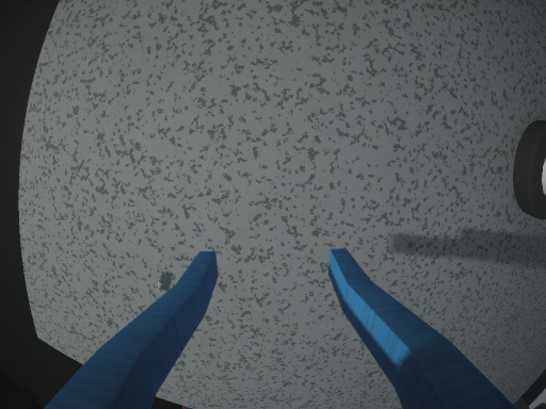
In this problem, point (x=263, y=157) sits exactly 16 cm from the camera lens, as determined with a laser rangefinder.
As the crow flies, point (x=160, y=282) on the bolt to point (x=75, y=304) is 11 cm.
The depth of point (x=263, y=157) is 16 cm.
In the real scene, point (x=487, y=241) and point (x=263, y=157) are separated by 20.2 cm, point to point.
